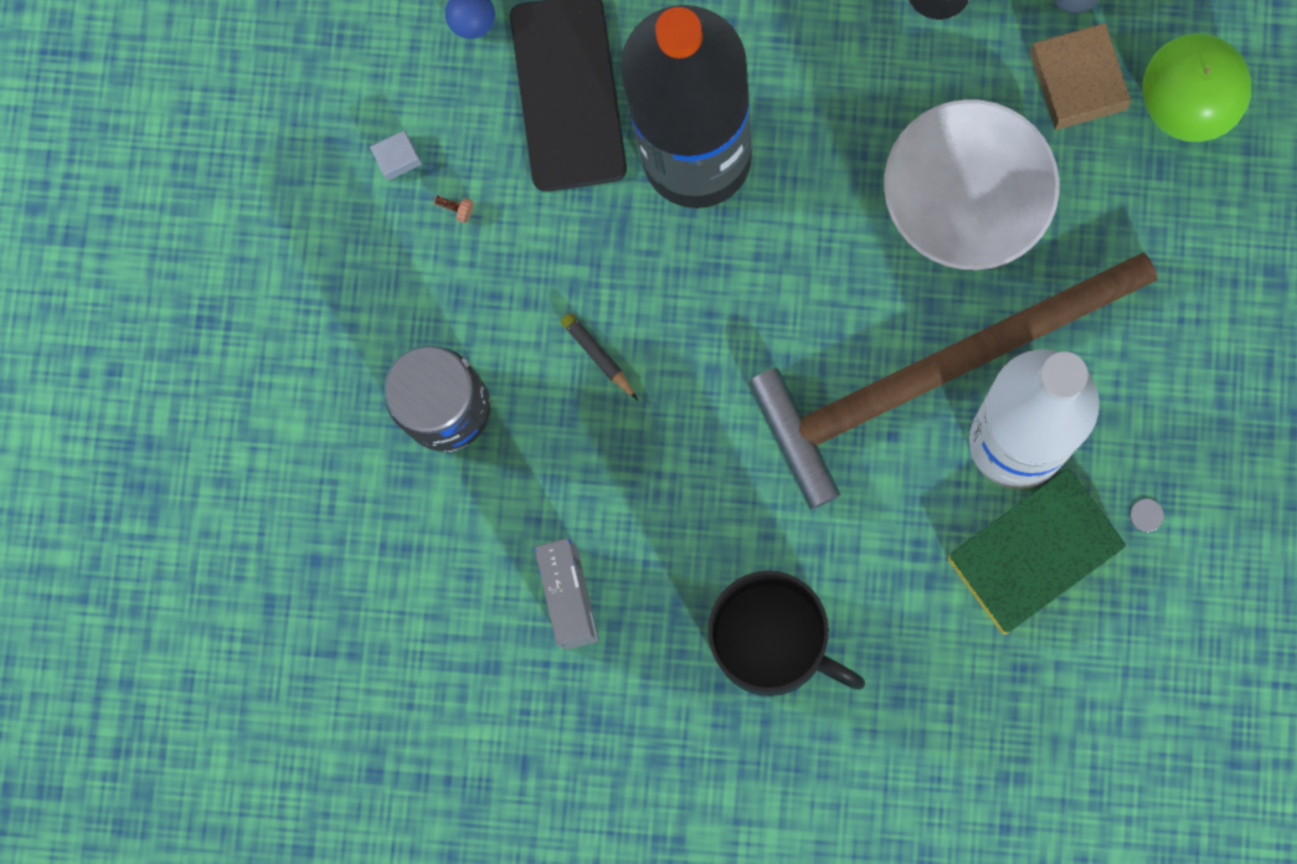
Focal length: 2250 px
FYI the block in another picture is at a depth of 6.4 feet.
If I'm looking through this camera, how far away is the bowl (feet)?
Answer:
5.9
